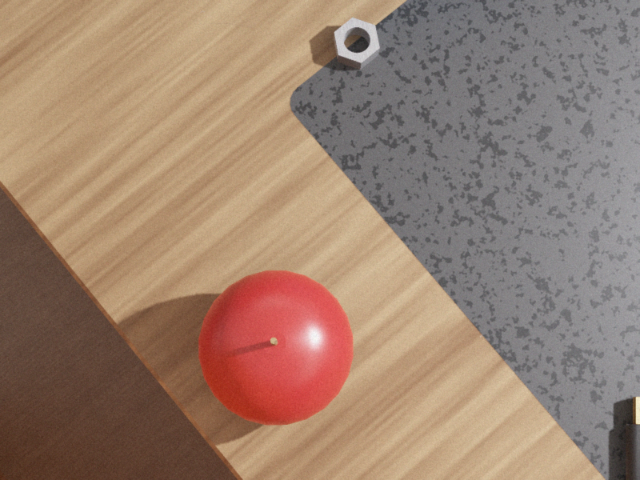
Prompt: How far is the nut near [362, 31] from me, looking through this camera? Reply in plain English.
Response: The nut near [362, 31] is at a depth of 0.504 meters.

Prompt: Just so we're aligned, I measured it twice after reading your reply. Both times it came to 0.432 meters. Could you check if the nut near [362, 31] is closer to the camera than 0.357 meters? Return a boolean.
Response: False

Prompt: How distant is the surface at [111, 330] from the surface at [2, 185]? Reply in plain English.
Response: Straight-line distance, the surface at [2, 185] to the surface at [111, 330]: 0.561 meters.

